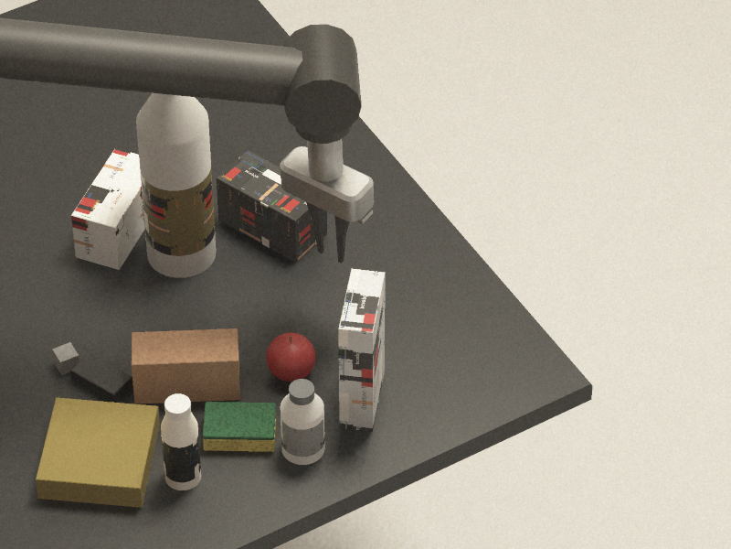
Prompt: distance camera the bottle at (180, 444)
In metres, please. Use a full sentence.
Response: The distance from the camera to the bottle at (180, 444) is 3.23 meters.

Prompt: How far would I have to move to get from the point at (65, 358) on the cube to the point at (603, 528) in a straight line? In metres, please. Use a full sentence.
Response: The 3D distance between the point at (65, 358) on the cube and the point at (603, 528) comes to 1.1 meters.

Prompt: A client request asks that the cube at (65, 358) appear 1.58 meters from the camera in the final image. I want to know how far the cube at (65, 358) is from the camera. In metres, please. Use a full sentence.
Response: In camera coordinates, the cube at (65, 358) has a depth of 3.41 meters.

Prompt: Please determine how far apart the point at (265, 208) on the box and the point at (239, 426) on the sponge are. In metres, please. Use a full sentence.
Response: The distance from the point at (265, 208) on the box to the point at (239, 426) on the sponge is 0.33 meters.

